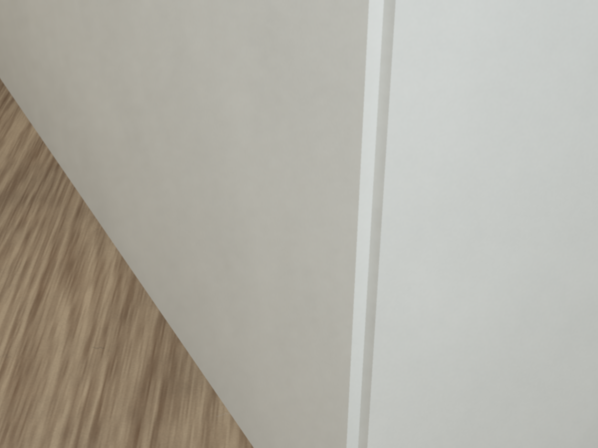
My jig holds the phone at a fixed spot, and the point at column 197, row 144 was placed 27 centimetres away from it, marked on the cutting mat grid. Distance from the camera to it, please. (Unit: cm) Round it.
It's 27 centimetres, as stated.

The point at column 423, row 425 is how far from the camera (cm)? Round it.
23 centimetres.

